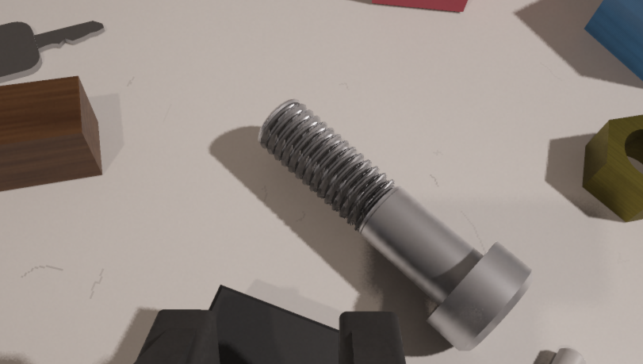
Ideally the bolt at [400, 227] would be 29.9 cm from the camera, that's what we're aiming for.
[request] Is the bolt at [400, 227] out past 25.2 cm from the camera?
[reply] no
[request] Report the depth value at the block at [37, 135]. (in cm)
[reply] 16.5 cm
